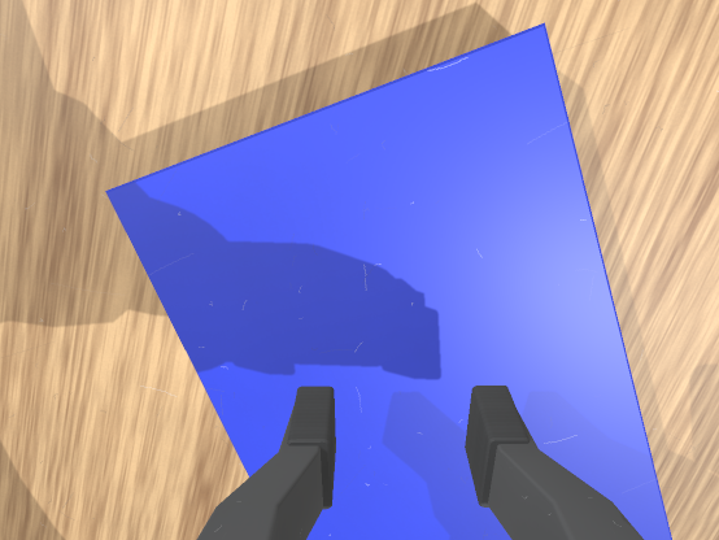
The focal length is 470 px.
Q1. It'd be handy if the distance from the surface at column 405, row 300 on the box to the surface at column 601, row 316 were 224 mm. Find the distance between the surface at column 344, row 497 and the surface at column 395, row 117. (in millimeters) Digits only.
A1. 129

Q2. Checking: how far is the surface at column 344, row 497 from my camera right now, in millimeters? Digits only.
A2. 168

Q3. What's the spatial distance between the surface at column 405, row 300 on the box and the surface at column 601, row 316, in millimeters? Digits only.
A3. 61

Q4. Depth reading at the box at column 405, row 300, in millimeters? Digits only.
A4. 145

